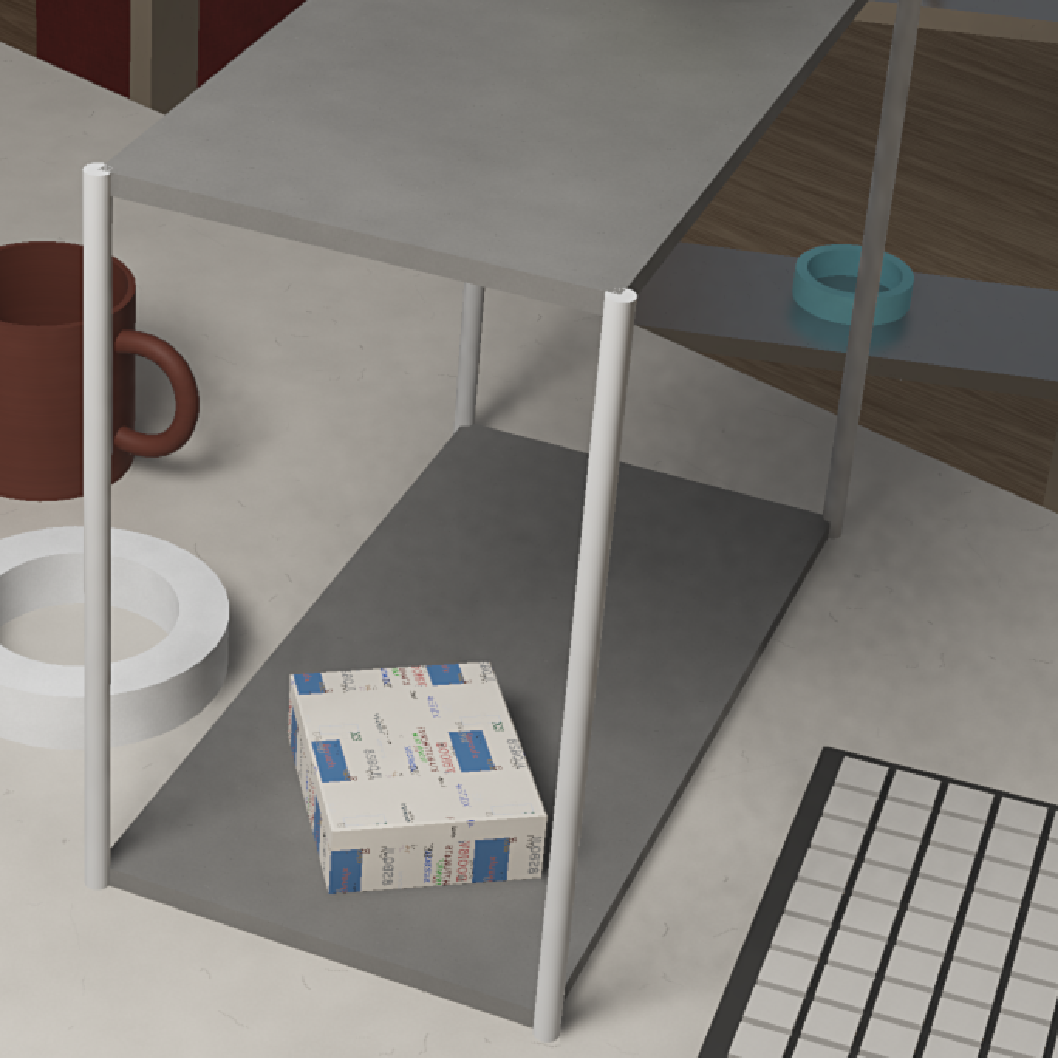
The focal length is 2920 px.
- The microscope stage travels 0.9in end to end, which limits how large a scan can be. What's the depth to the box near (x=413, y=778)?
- Approximately 39.6in.
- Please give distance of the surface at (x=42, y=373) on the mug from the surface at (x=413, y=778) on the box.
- About 10.7in.
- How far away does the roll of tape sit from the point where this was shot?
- Roughly 41.9in.
